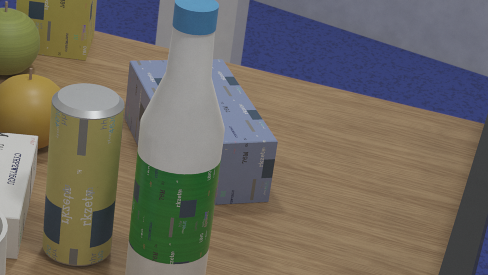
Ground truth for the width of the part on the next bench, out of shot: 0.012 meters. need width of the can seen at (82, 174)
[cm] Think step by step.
Depth: about 97.8 cm
Opposite edges: (47, 172), (117, 178)
Apparent span = sqrt((117 - 47)^2 + (178 - 172)^2) = 70 px
Focal length: about 1320 px
True span = depth * apparent span / focal length = 97.8 * 70 / 1320 = 5.2 cm
